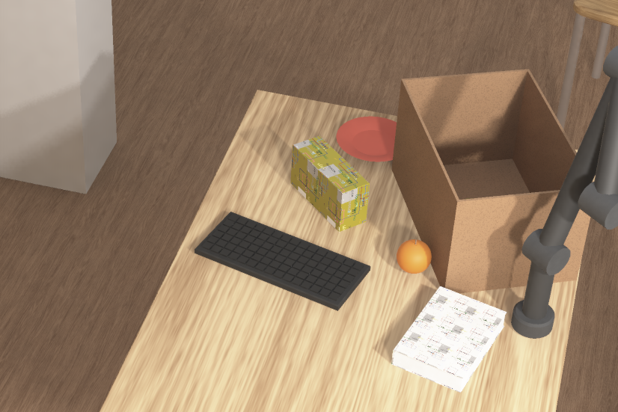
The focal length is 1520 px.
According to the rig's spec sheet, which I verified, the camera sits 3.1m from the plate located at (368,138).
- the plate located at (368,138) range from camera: 3.1m.
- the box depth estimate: 2.8m.
